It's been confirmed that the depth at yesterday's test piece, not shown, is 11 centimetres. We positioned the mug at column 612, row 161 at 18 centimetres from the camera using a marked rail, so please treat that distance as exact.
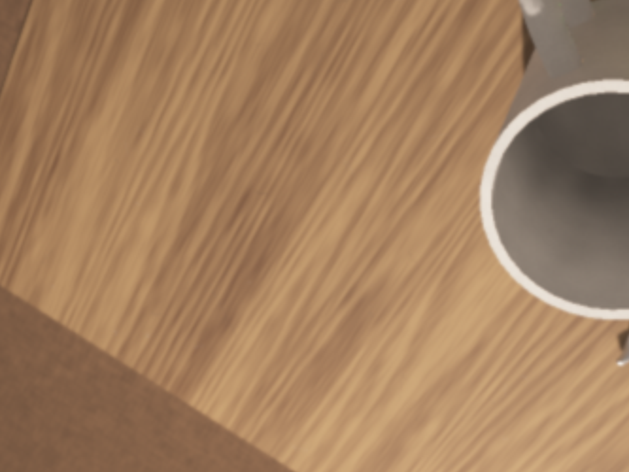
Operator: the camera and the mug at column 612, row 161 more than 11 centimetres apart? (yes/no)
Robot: yes
